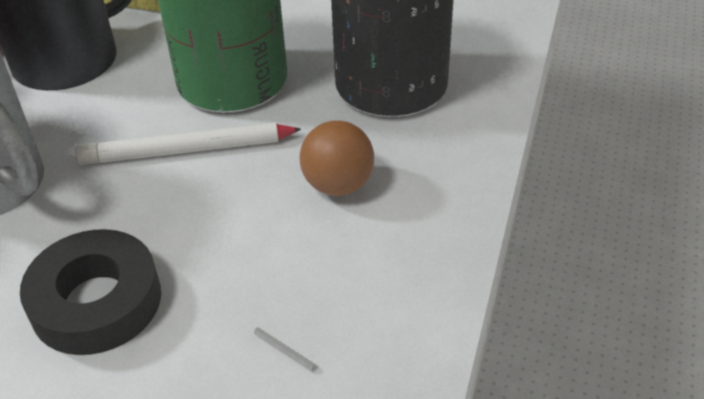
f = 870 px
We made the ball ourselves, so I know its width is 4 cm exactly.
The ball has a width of 4 cm.
